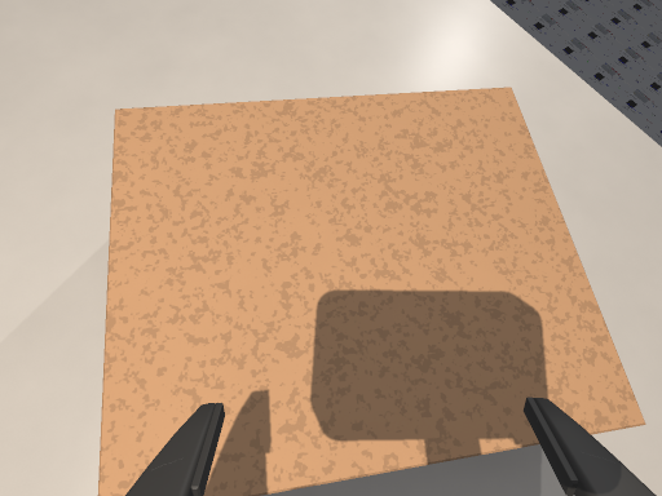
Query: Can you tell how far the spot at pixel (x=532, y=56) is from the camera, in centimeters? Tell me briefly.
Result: Estimated at 37.3 centimetres.
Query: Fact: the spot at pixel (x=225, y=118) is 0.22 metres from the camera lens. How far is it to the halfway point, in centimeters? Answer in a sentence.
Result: It works out to 11 centimetres.
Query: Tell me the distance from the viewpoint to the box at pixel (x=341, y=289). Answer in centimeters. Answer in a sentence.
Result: The camera is 19 centimetres from the box at pixel (x=341, y=289).
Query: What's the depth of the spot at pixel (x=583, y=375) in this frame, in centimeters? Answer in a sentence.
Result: The depth is 18.4 centimetres.
